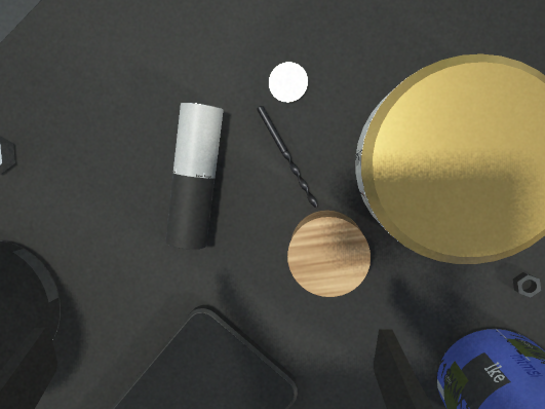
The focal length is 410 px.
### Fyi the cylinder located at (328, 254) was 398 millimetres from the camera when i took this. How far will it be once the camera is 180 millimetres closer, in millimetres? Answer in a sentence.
Going by the figure you gave, it's 218 millimetres.

